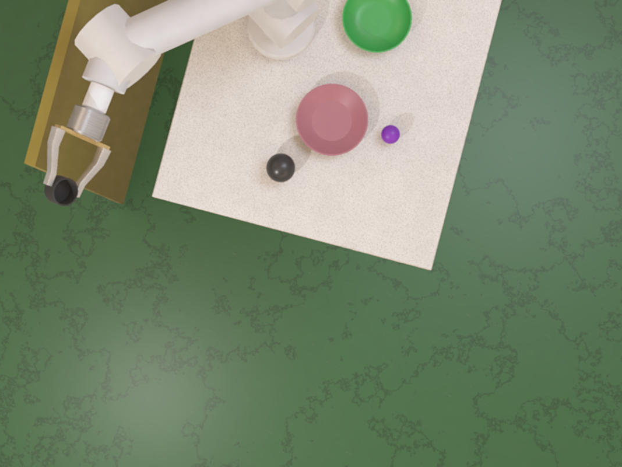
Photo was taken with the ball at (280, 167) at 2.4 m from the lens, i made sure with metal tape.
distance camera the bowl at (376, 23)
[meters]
2.46 m from the camera.
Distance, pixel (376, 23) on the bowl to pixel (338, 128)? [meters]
I get 0.21 m.
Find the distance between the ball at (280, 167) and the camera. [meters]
2.4 m, going by the figure you gave.
